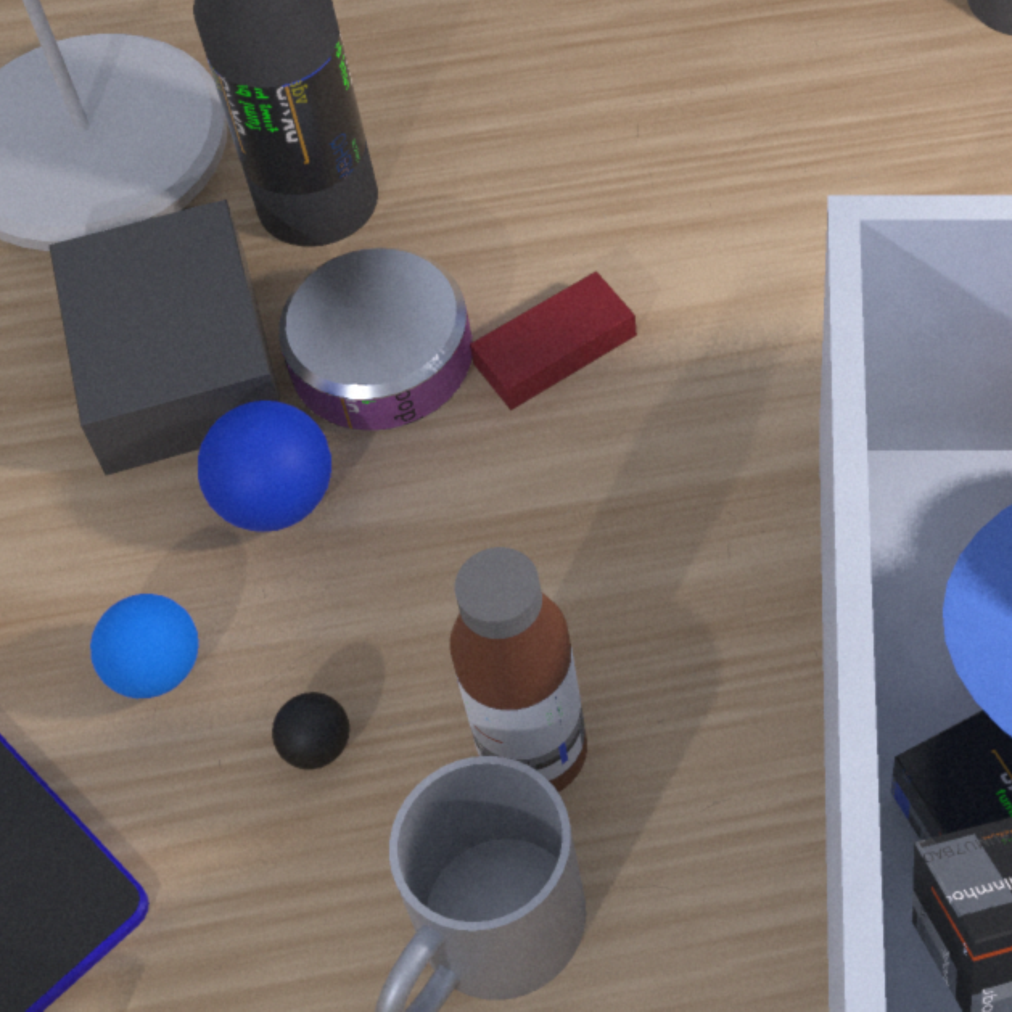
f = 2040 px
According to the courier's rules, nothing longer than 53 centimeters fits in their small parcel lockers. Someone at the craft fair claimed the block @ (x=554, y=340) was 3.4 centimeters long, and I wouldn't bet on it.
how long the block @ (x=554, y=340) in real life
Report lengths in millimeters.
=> It's about 73mm long.
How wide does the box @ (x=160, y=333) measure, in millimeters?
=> Just about 84mm.
